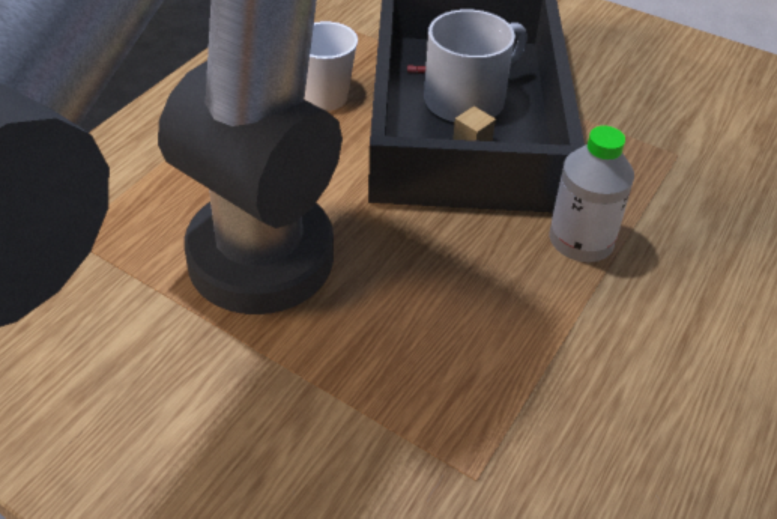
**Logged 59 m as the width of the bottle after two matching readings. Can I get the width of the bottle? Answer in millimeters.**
Roughly 59 mm. The 59 m figure must have the wrong number or unit.

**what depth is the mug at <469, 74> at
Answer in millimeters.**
I'd say 925 mm.

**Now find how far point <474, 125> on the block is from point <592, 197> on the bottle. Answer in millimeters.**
That's roughly 182 mm.

